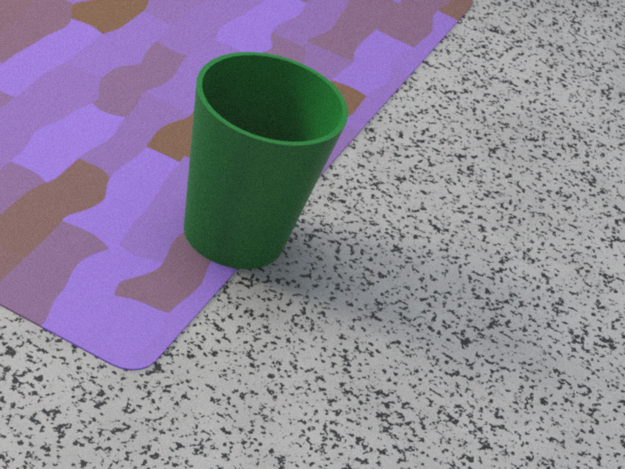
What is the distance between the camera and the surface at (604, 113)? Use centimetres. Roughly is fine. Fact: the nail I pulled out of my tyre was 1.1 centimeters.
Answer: around 110 centimeters
